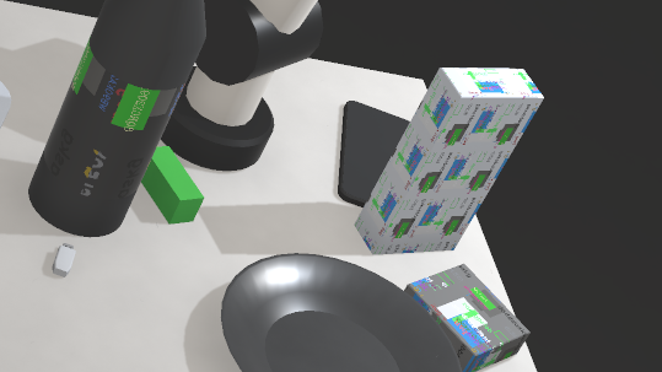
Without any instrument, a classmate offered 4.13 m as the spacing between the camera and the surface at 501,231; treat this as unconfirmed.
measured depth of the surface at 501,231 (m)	3.29
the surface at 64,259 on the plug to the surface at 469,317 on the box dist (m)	0.33
